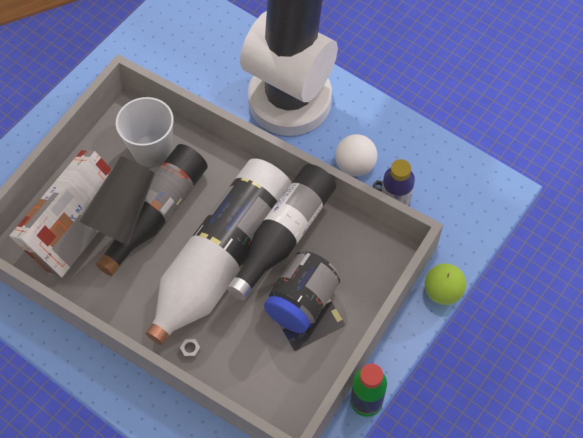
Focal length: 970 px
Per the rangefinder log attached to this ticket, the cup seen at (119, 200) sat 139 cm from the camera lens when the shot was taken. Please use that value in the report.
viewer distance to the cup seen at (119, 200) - 139 cm
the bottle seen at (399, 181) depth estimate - 145 cm
